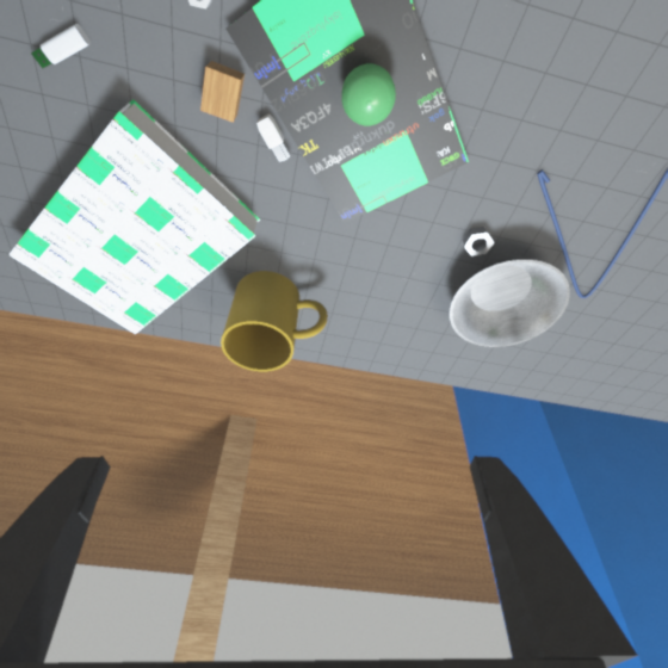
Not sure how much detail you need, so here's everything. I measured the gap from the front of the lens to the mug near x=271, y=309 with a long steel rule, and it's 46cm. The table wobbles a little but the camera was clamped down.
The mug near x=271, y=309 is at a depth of 46cm.
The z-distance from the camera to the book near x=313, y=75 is 35cm.
